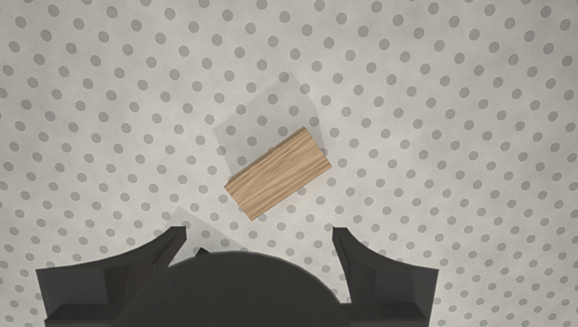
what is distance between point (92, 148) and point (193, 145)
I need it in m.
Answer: about 0.098 meters
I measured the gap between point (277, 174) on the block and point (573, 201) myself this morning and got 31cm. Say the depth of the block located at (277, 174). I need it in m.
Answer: about 0.207 meters
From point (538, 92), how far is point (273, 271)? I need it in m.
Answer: about 0.309 meters
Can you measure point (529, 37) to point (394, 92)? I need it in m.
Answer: about 0.126 meters
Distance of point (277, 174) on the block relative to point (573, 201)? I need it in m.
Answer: 0.31 meters
